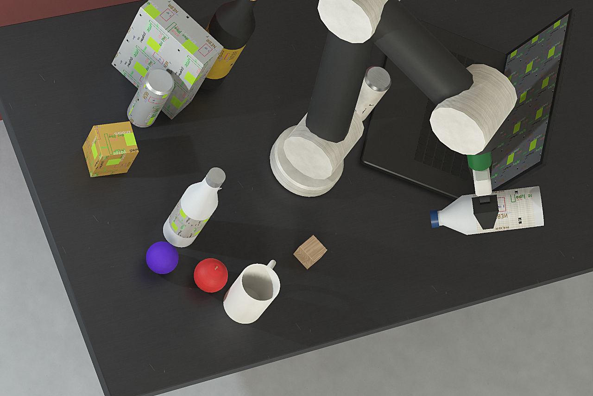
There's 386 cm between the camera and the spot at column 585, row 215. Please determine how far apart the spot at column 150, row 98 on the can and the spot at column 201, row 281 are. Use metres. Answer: 0.33m
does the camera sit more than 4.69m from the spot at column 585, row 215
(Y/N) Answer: N
